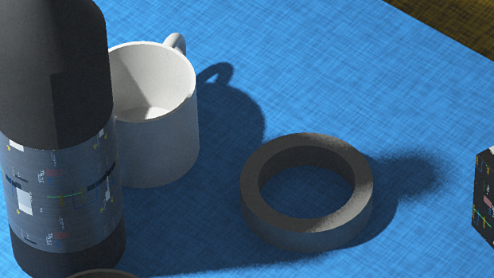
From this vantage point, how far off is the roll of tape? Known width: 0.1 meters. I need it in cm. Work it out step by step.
True size = 10.0 cm (as stated)
Endpoints: (240, 192), (372, 192)
Apparent size = 372 − 240 = 132 px
Focal length ≈ 2530 px
Distance = focal length × true size / apparent size = 2530 × 10.0 / 132 = 191.7 cm
